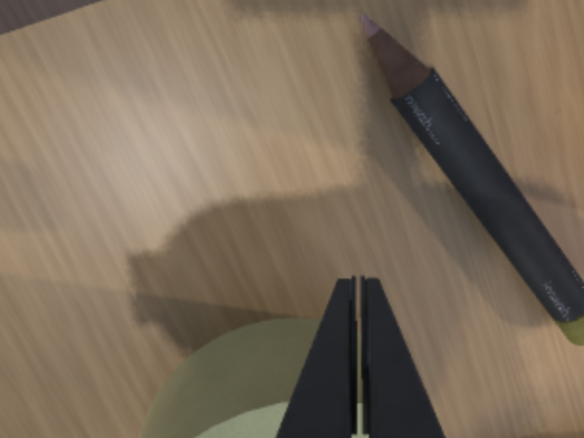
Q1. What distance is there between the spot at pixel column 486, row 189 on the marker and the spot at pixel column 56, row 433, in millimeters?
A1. 154 millimetres

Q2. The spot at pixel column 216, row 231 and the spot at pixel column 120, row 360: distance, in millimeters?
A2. 50 millimetres

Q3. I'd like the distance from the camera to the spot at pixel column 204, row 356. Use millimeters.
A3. 173 millimetres

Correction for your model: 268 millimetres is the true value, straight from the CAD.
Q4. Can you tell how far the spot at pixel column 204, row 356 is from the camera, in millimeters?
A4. 268 millimetres

